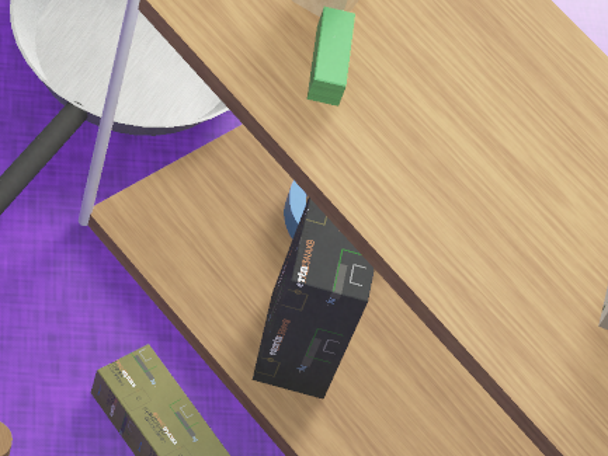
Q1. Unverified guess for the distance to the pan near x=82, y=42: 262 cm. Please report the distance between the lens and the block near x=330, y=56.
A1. About 149 cm.

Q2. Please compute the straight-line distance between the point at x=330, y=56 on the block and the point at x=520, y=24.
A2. About 18 cm.

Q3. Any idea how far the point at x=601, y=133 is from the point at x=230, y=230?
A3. About 38 cm.

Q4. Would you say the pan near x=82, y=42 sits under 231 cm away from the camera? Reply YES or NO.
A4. YES.

